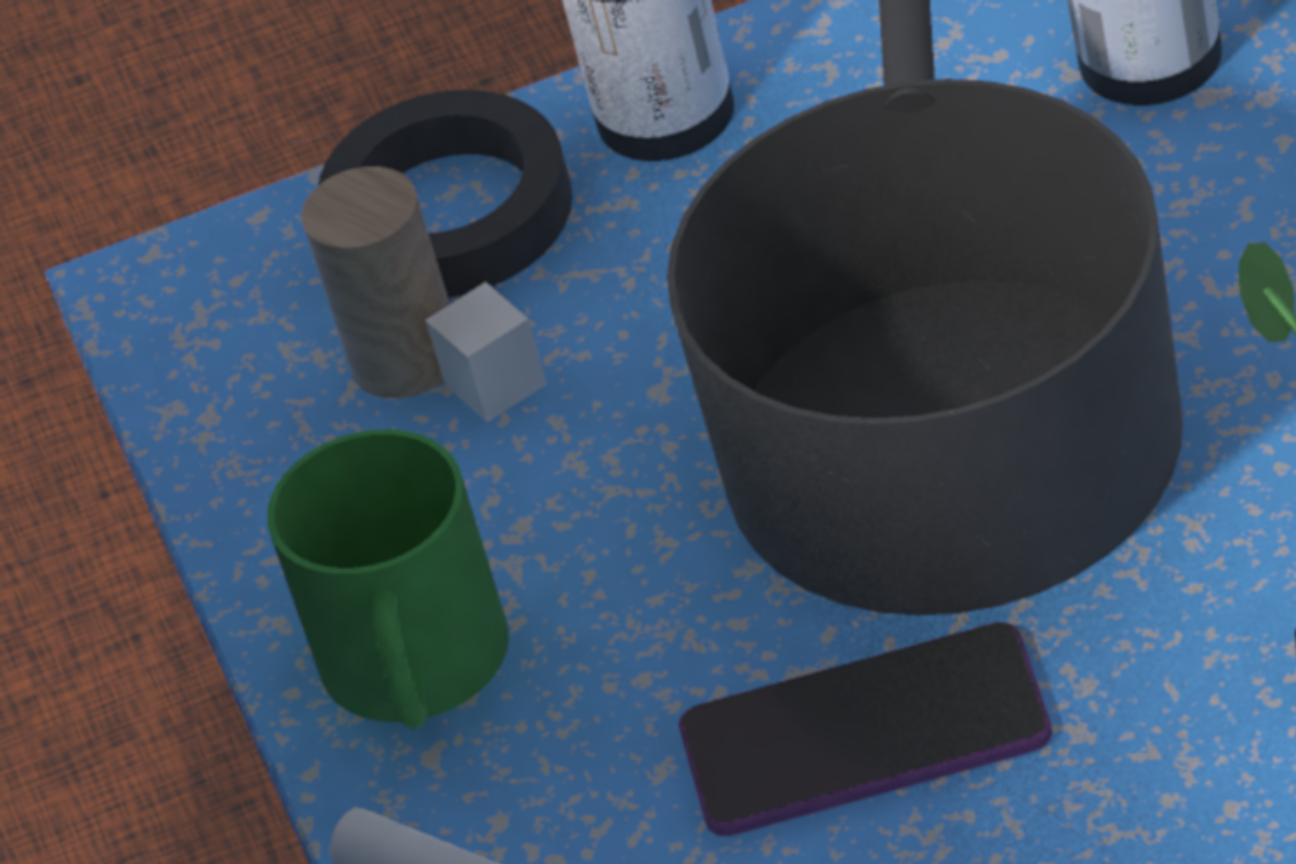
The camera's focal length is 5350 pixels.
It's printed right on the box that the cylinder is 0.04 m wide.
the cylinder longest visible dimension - 0.08 m
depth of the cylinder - 1.84 m
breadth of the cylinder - 0.04 m
